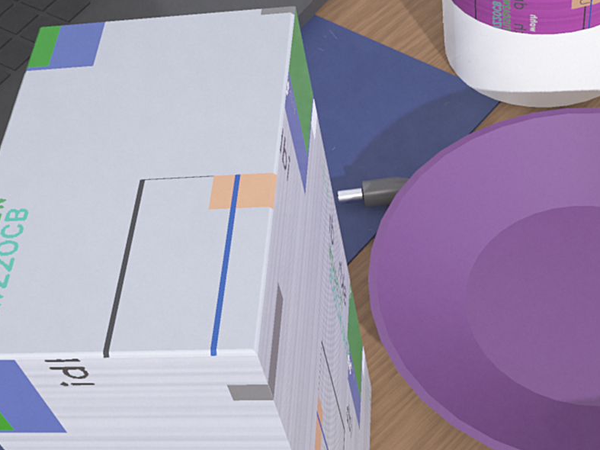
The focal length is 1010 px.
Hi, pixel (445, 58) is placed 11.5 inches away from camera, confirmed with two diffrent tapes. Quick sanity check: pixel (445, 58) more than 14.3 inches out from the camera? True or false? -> false
